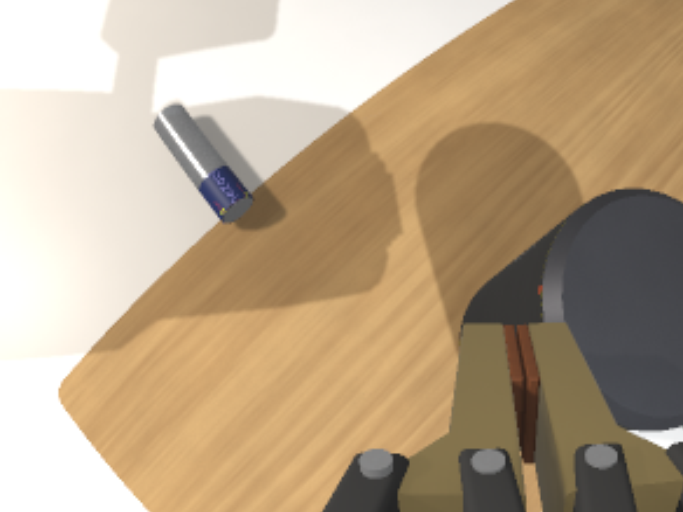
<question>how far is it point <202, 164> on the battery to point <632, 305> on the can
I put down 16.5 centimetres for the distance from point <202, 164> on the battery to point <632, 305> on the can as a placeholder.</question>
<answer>Approx. 18.9 centimetres.</answer>
